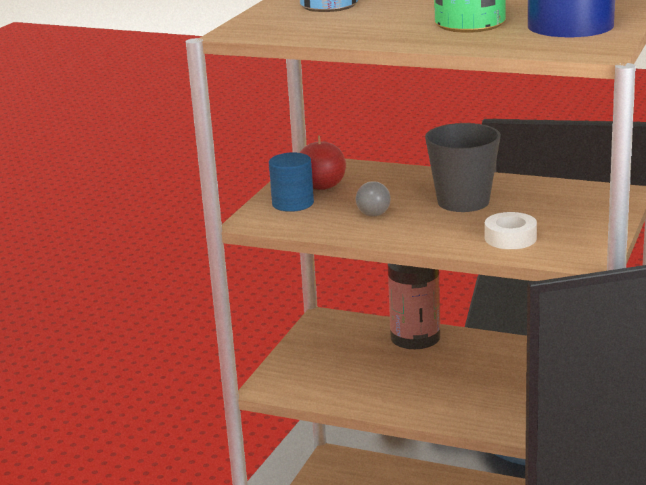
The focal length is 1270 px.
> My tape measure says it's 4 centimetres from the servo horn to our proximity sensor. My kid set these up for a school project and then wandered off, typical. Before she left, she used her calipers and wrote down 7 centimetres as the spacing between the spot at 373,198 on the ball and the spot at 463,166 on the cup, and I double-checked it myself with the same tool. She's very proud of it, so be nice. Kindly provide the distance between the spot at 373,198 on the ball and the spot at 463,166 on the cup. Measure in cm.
7 centimetres
